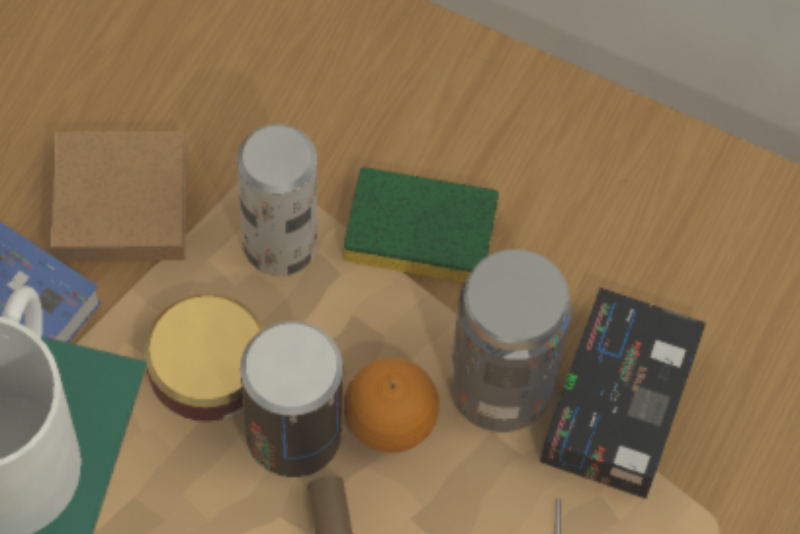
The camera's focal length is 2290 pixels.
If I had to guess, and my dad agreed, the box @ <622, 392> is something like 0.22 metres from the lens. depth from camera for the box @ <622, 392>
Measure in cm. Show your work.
True size ≈ 7.6 cm
Endpoints: (569, 374), (676, 411)
Size in pixels = √((676 - 569)² + (411 - 374)²) = 113 px
Depth = focal length · true size / size in pixels = 2290 · 7.6 / 113 = 154.0 cm
